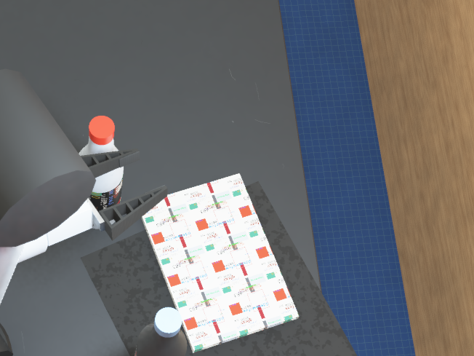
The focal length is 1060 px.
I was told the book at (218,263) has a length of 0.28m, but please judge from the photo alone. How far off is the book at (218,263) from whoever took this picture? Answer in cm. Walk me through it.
Real size: about 22.5 cm
Opposite edges: (189, 188), (246, 335)
Size in the image = sqrt((246 - 189)^2 + (335 - 188)^2) = 158 px
Distance from the camera = focal length * real size / size in the image = 1060 * 22.5 / 158 = 150.9 cm
